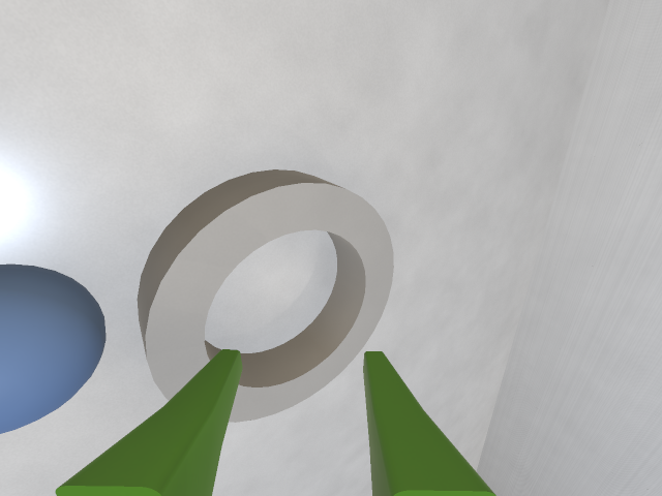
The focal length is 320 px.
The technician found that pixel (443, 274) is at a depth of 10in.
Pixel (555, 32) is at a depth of 8.5in.
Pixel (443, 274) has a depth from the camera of 10in.
